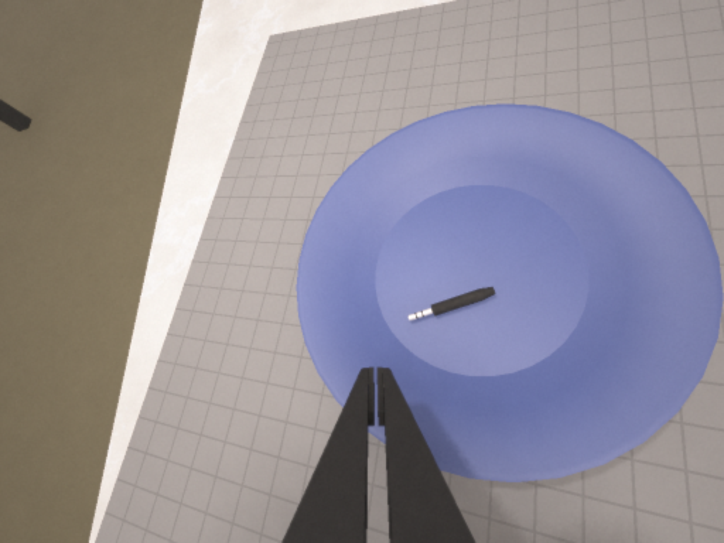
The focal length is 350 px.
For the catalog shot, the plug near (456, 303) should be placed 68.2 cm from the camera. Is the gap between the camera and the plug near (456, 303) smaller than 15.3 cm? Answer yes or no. no
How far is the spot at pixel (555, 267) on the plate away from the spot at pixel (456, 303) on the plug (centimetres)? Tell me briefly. Roughly 5.5 cm.
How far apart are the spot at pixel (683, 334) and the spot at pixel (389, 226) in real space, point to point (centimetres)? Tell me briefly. My estimate is 14.8 cm.
